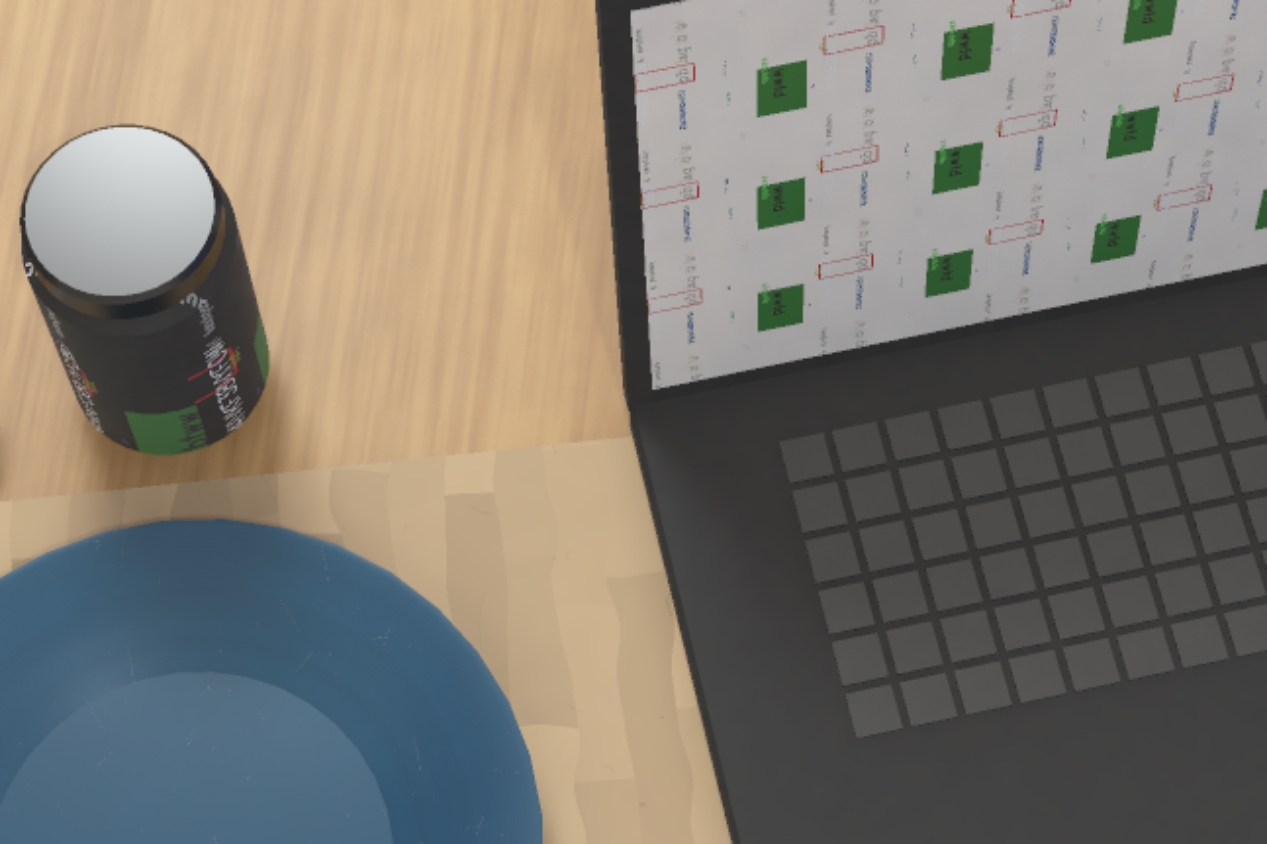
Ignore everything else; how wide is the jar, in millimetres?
67 mm
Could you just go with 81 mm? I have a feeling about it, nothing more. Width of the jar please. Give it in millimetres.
67 mm
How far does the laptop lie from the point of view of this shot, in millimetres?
1098 mm
